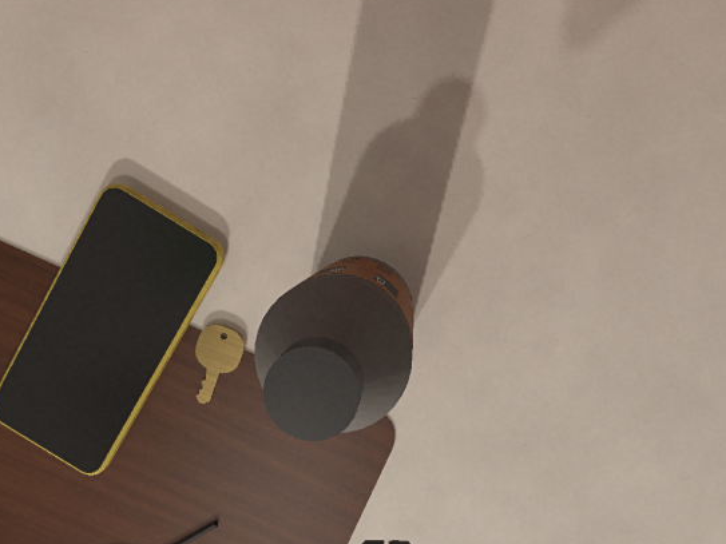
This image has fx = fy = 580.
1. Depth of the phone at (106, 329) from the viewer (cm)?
32.9
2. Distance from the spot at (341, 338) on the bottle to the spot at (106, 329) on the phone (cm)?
19.4
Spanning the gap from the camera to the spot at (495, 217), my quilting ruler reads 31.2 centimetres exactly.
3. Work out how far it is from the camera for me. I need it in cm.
31.2
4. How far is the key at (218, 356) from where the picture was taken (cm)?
33
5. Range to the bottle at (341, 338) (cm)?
19.3
